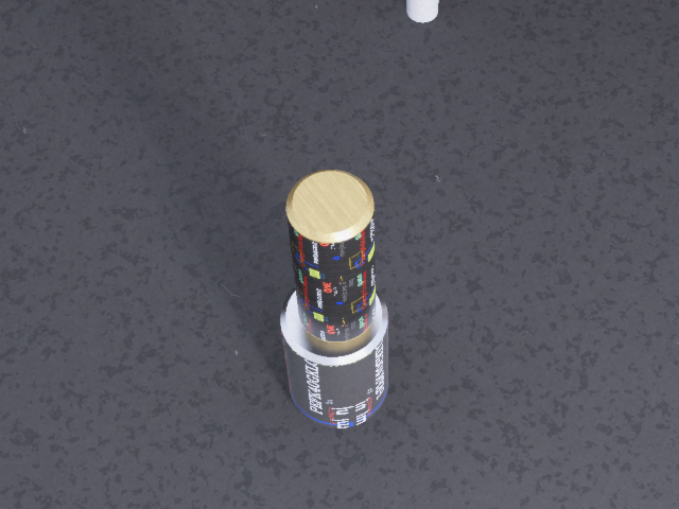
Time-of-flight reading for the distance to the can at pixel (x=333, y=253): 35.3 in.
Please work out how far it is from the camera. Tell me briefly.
That's 35.3 in.

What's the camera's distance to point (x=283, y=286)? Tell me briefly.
46.4 in from the camera.

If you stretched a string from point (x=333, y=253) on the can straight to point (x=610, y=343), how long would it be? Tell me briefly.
It comes to 13.6 in.

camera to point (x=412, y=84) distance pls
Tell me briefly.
It's 50.9 in away.

